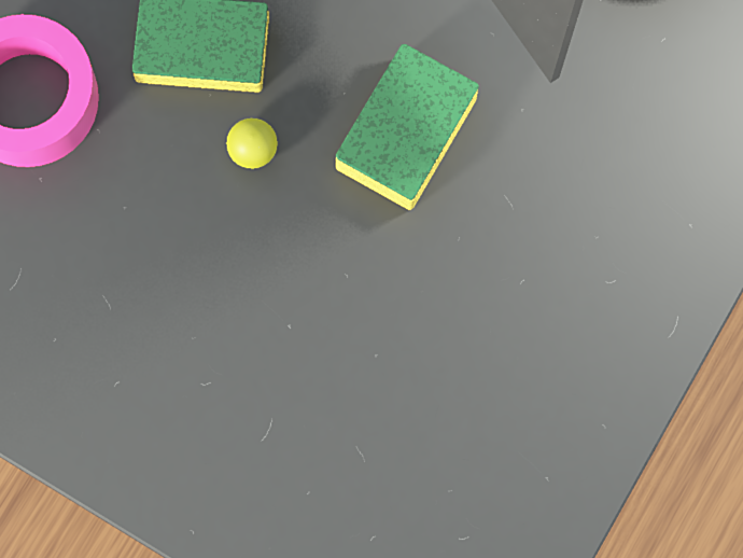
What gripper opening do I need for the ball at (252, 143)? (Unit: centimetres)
Maybe 4 centimeters.
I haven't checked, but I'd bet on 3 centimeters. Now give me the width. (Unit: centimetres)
It measures about 4 centimeters.
